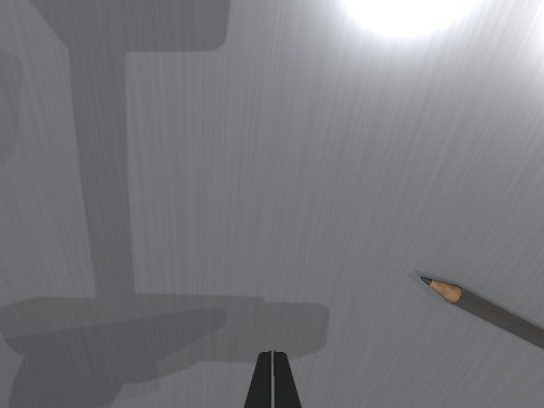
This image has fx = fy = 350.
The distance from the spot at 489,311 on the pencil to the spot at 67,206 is 17.1 centimetres.
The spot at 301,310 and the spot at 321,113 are 9.1 centimetres apart.
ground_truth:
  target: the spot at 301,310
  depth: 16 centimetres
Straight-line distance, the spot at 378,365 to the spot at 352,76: 14.6 centimetres.
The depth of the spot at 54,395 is 20.7 centimetres.
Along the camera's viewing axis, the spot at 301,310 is 16 centimetres out.
